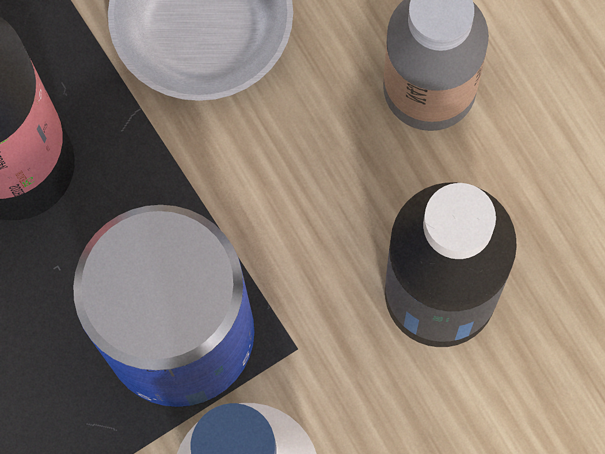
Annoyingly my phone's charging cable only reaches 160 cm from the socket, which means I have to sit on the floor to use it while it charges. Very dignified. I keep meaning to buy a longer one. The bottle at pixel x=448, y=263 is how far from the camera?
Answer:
73.7 cm
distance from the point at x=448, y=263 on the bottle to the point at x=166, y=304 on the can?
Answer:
12.3 cm
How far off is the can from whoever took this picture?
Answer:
74.3 cm
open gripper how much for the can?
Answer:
7.2 cm
